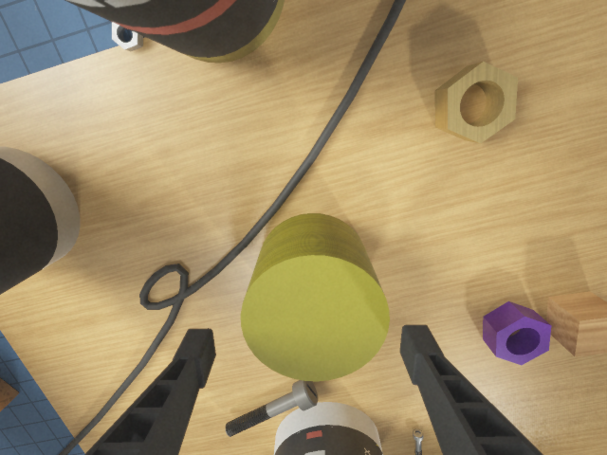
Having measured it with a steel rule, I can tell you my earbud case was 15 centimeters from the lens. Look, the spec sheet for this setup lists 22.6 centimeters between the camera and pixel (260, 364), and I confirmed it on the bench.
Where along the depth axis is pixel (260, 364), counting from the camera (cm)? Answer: 22.6 cm
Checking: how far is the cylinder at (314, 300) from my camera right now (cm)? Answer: 14.1 cm
